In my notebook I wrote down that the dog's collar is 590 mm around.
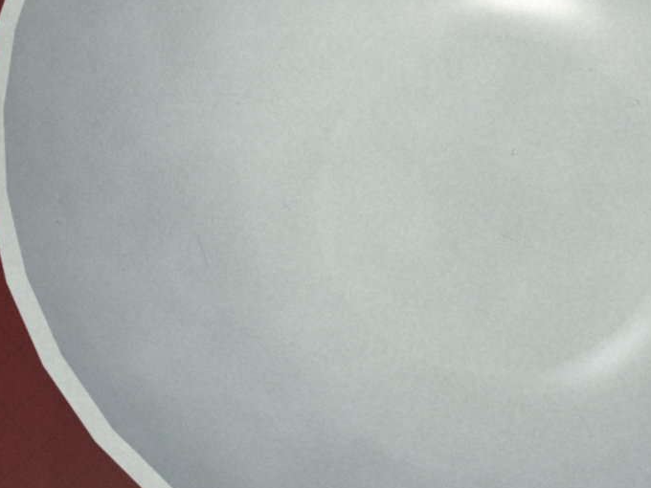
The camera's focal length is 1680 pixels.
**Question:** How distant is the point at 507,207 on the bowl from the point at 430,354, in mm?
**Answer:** 31 mm

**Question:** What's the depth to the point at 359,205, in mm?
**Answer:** 307 mm

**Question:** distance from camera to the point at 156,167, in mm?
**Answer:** 294 mm

